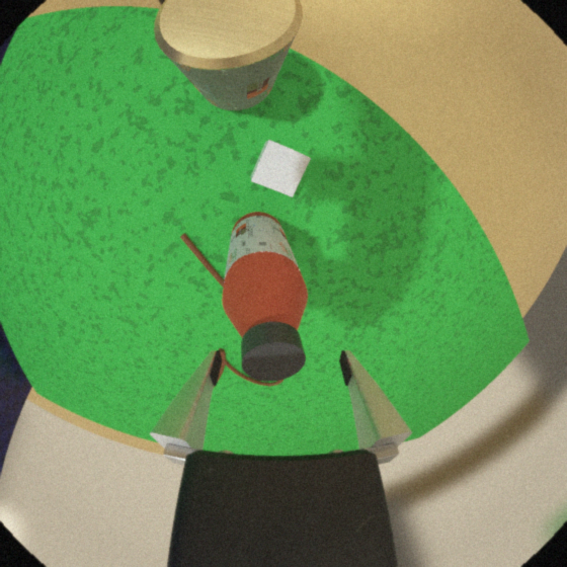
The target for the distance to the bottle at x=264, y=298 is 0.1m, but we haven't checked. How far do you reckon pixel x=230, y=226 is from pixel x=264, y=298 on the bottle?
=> Roughly 0.13m
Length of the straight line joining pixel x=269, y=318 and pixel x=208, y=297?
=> Roughly 0.18m
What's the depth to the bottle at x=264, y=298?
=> Roughly 0.11m
